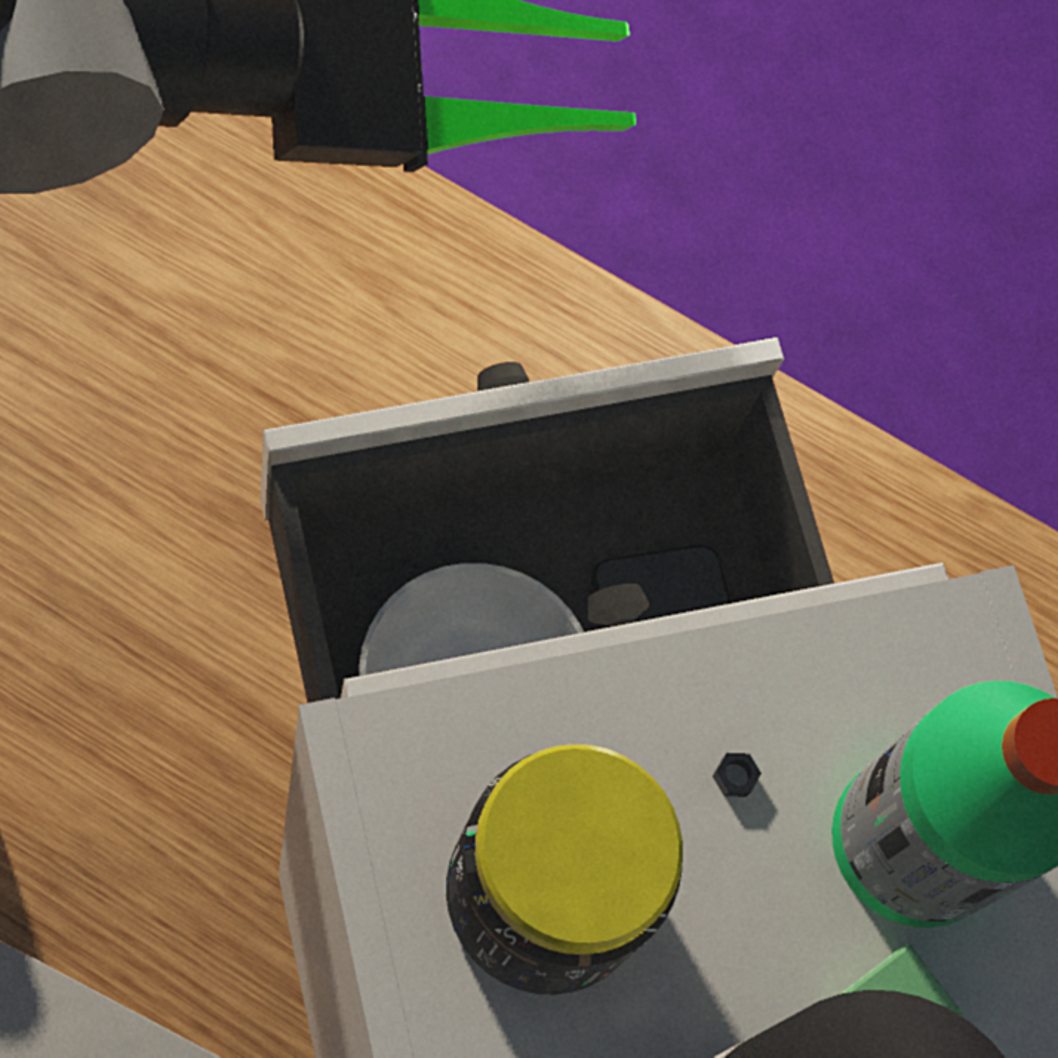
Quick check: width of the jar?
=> Approx. 7.7 cm.
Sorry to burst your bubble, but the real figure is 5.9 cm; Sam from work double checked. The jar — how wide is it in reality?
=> 5.9 cm.
